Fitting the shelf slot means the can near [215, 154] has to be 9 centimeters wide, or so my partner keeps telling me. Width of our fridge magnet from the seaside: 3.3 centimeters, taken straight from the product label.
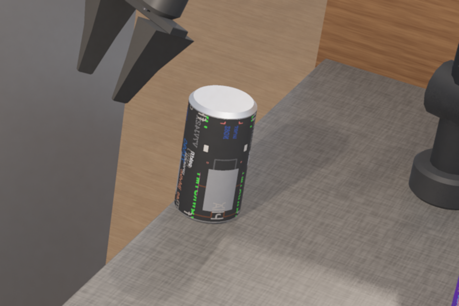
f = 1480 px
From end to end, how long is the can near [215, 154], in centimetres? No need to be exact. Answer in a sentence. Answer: The longest visible dimension of the can near [215, 154] is 13 centimeters.
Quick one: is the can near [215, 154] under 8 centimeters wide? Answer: yes
